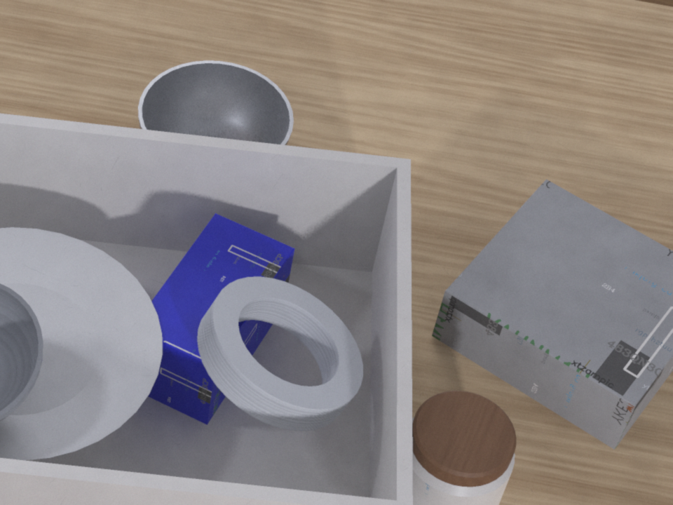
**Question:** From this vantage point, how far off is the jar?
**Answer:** 1056 millimetres.

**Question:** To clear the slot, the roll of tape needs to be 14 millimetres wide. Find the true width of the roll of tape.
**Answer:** 111 millimetres.

